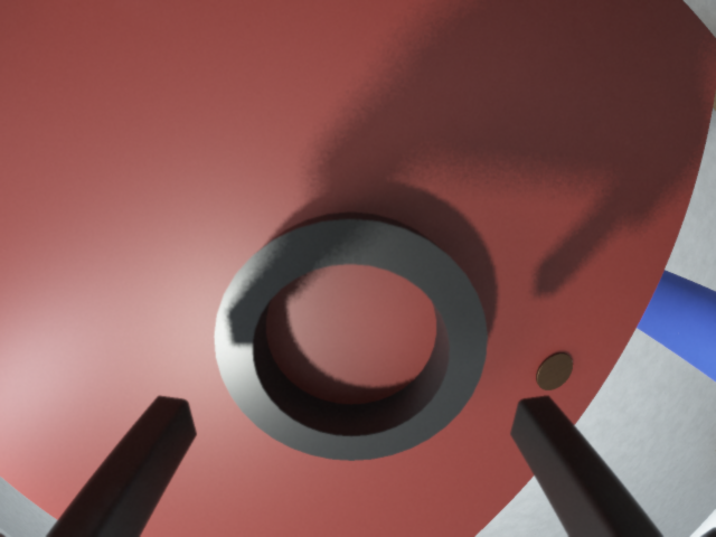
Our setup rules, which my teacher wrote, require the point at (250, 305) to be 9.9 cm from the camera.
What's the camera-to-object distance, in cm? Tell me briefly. Close to 12.5 centimeters.
